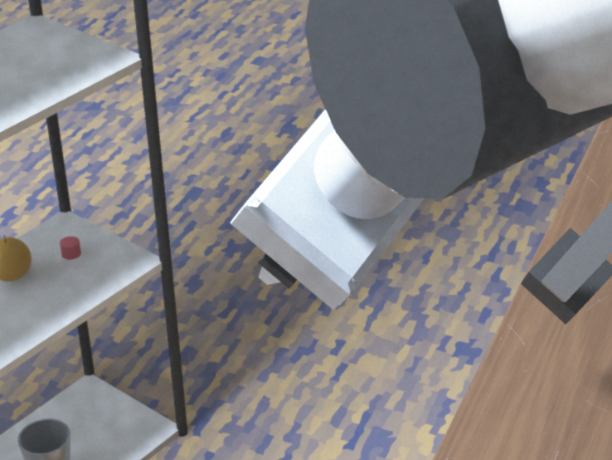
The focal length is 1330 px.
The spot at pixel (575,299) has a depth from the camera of 75 centimetres.
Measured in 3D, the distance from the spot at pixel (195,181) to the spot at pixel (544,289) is 185 centimetres.
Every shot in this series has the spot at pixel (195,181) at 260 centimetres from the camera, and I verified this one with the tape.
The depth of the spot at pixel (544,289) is 76 centimetres.
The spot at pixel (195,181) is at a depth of 260 centimetres.
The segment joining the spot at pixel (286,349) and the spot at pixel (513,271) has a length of 45 centimetres.
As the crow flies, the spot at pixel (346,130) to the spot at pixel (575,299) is 32 centimetres.
